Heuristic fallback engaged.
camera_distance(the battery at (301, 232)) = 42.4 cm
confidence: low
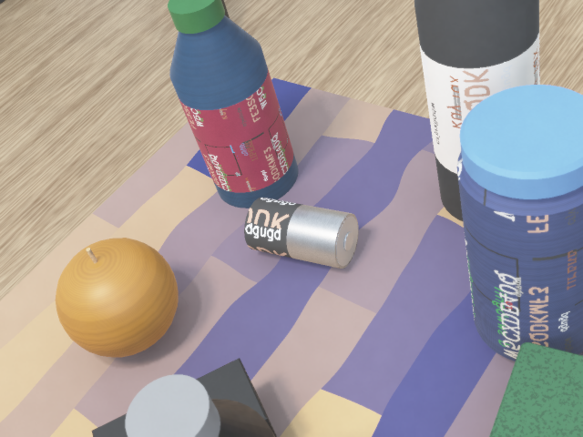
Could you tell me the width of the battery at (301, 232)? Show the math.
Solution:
Distance ≈ 46.5 cm
Edge pixels: (295, 258), (306, 204)
Apparent span = √((306 - 295)² + (258 - 204)²) = 55 px
Focal length ≈ 790 px
Actual span = distance × apparent span / focal length = 46.5 × 55 / 790 = 3.2 cm
